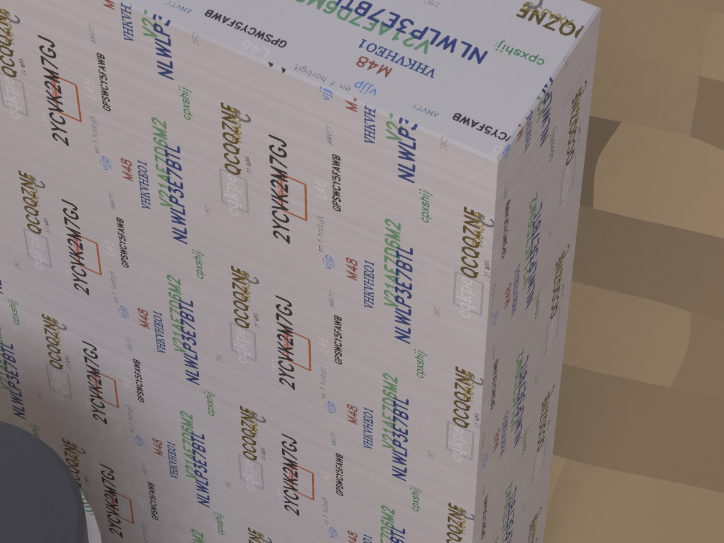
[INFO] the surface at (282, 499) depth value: 79 centimetres
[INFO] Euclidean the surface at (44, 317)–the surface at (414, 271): 15.8 centimetres
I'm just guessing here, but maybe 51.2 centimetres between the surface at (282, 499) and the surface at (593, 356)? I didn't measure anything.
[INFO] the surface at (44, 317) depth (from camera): 78.1 centimetres
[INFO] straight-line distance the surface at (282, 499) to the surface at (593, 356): 17.6 centimetres
